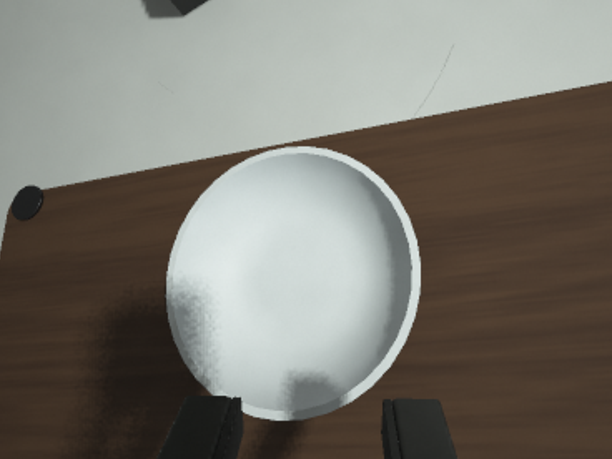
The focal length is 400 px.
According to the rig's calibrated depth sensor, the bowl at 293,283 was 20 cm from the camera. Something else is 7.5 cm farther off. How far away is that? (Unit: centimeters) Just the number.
27.5
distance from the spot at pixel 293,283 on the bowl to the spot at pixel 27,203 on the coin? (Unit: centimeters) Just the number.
19.6
